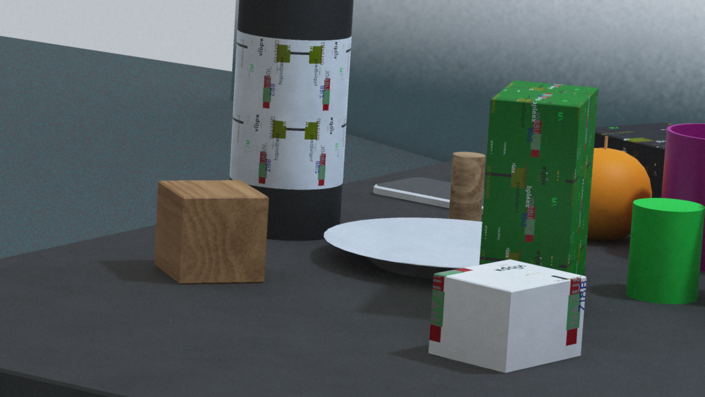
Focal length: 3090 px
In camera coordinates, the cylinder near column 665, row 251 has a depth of 2.22 m.
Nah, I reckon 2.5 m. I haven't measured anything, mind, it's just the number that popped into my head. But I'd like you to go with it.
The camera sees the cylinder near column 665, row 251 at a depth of 2.22 m.
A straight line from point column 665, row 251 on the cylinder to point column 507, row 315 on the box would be 0.27 m long.
